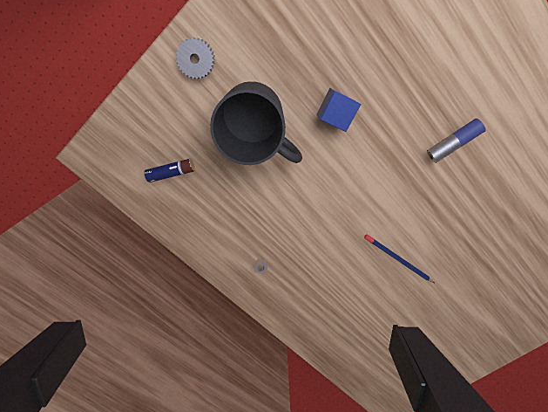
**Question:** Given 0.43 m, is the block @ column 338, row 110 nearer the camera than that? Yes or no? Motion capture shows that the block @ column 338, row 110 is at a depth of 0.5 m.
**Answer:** No.

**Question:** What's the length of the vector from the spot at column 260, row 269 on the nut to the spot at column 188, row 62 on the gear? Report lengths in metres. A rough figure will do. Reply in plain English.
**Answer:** It comes to 0.37 m.

